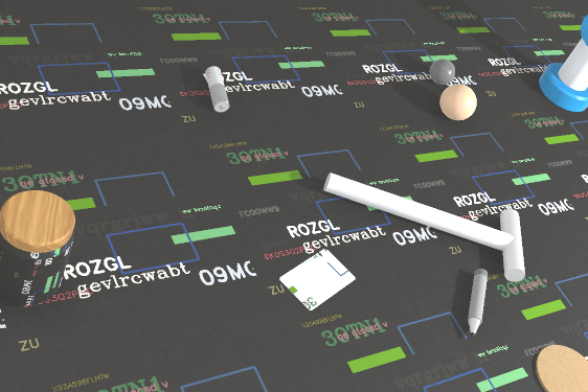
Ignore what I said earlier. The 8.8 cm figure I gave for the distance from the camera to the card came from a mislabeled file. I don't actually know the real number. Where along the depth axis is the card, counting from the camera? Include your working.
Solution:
True size ≈ 5.2 cm
Edges: (305, 261), (330, 296)
Size in the image = sqrt((330 - 305)^2 + (296 - 261)^2) = 43 px
Focal length ≈ 890 px
Depth = focal length * true size / size in the image = 890 * 5.2 / 43 = 107.6 cm
